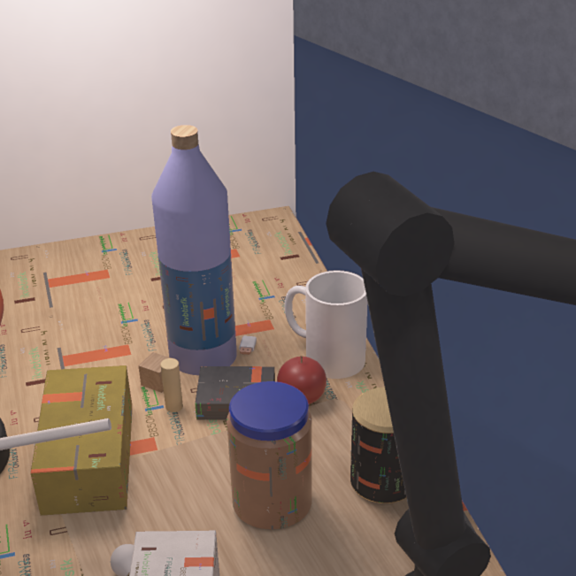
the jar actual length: 15.6 centimetres
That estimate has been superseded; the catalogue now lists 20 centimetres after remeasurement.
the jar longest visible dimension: 20 centimetres
